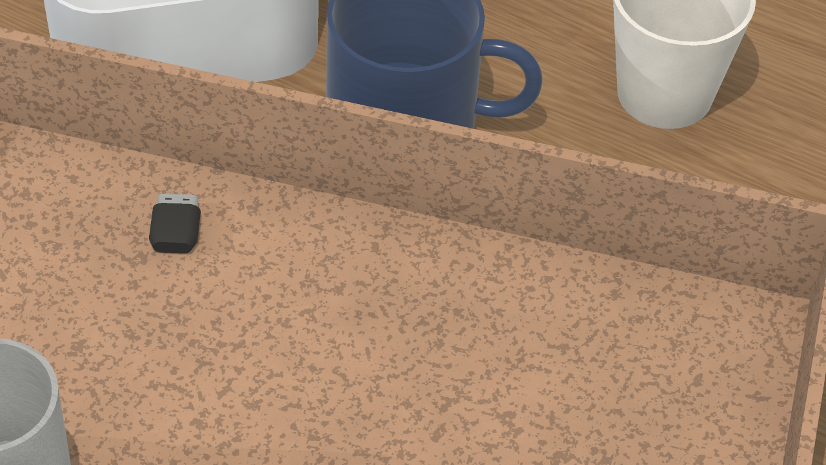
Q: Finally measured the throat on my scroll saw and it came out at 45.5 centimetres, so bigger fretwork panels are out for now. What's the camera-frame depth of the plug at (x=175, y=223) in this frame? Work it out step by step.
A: Actual size ≈ 2.7 cm
Opposite edges: (151, 220), (198, 226)
Size in the image = √((198 − 151)² + (226 − 220)²) = 47 px
Focal length ≈ 2050 px
Distance = focal length × actual size ÷ size in the image = 2050 × 2.7 ÷ 47 = 117.8 cm
